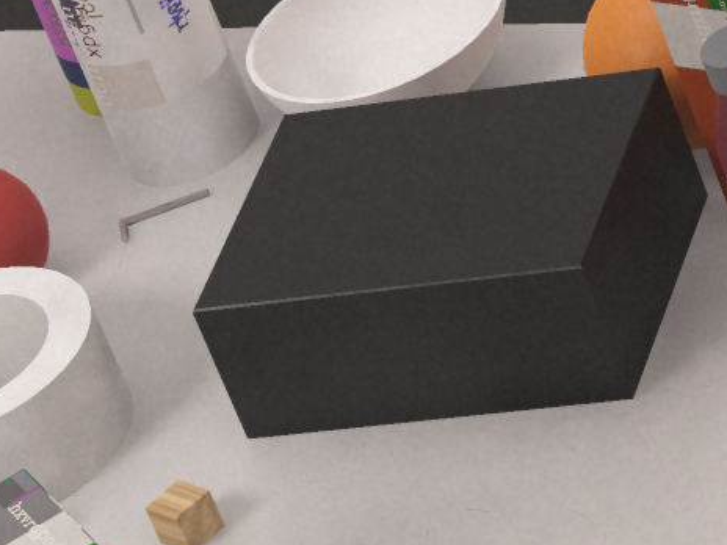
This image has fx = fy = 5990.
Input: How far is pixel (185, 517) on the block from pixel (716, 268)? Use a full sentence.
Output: The straight-line distance between pixel (185, 517) on the block and pixel (716, 268) is 0.23 m.
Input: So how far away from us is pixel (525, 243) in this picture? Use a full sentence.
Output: The distance between the lens and pixel (525, 243) is 2.25 m.
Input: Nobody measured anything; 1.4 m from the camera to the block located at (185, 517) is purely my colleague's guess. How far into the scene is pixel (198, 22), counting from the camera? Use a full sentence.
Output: In camera coordinates, pixel (198, 22) has a depth of 2.47 m.
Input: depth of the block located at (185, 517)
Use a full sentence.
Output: The range from the camera to the block located at (185, 517) is 2.27 m.
